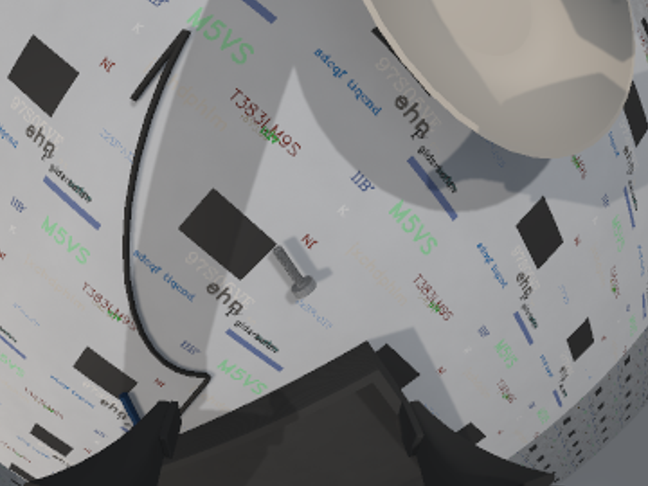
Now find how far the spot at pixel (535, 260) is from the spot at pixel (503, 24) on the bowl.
I get 6.3 in.

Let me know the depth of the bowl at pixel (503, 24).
The camera is 6.3 in from the bowl at pixel (503, 24).

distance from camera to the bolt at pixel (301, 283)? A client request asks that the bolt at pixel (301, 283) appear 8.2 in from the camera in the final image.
I'd say 7.5 in.

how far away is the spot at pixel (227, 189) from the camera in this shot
It's roughly 7 in from the lens.

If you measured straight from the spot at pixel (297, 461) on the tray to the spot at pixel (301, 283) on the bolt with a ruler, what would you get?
roughly 7.2 in

